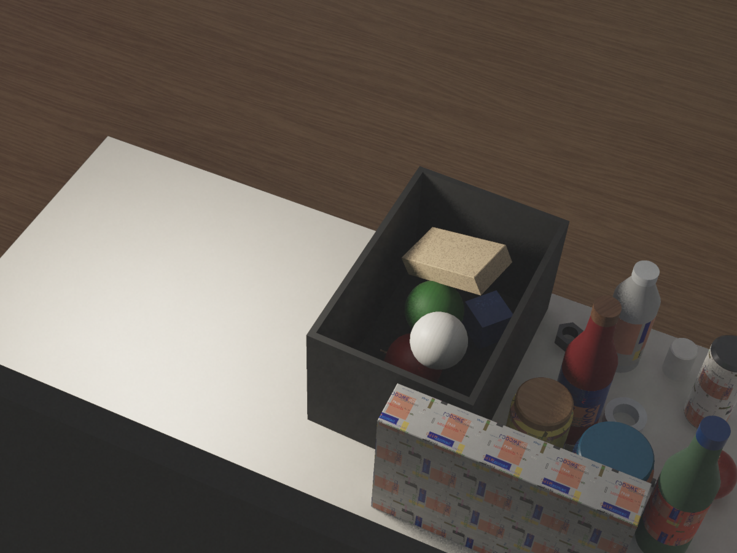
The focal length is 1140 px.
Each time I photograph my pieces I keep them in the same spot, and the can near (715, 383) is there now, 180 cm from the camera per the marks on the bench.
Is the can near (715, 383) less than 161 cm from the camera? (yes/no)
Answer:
No
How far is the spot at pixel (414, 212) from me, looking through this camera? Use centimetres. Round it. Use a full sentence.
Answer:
The distance between the lens and the spot at pixel (414, 212) is 199 cm.
